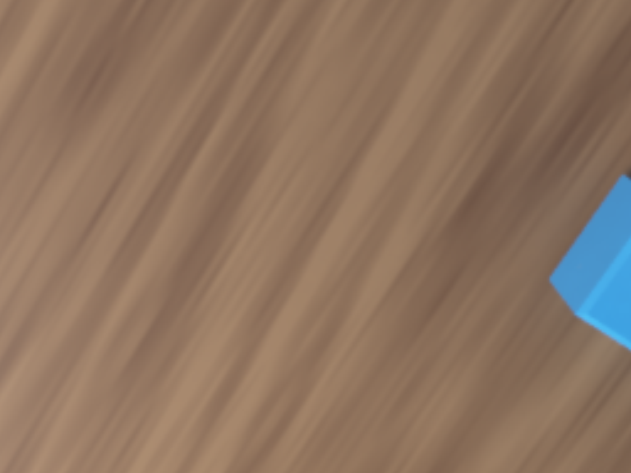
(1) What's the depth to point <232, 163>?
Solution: 11.2in.
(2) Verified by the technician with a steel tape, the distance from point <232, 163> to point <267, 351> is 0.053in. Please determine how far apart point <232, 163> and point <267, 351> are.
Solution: 0.053in can't be right. It looks like about 1.7in.
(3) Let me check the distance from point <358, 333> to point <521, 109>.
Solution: 2.5in.
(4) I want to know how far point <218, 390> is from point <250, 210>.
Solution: 1.7in.
